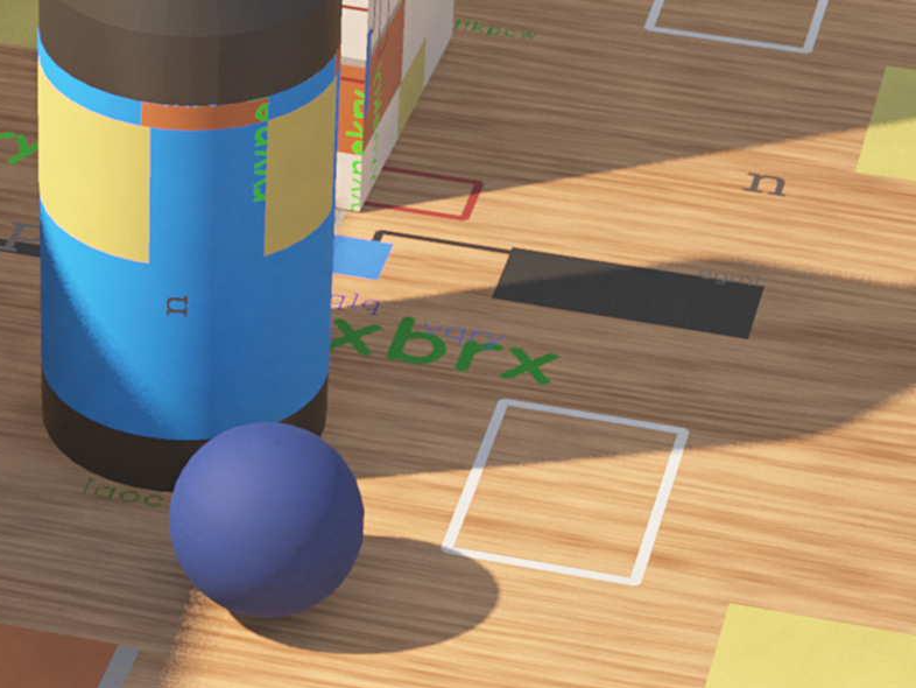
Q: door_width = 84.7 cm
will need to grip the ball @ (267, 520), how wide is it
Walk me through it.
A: Distance from the camera ≈ 92.3 cm
Edges: (169, 520), (364, 520)
Span in pixels = 364 - 169 = 195 px
Focal length ≈ 4260 px
Physical span = distance from the camera * span in pixels / focal length = 92.3 * 195 / 4260 = 4.2 cm
